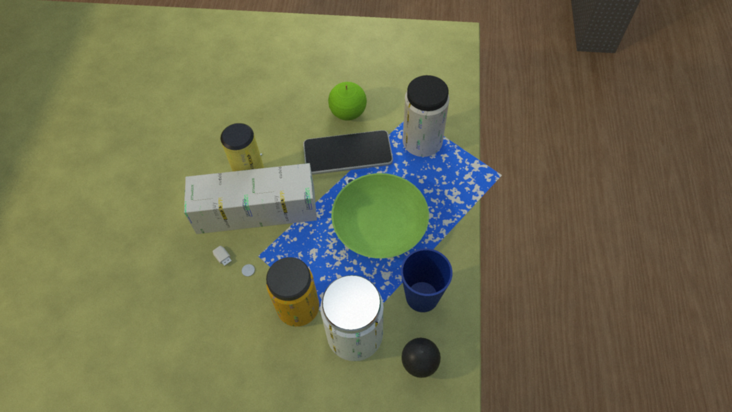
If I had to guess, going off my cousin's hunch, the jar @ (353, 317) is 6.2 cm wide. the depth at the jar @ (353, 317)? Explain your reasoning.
Real size: about 8.1 cm
Edges: (322, 318), (382, 318)
Size in the image = 382 - 322 = 60 px
Focal length: about 590 px
Distance = focal length * real size / size in the image = 590 * 8.1 / 60 = 79.7 cm
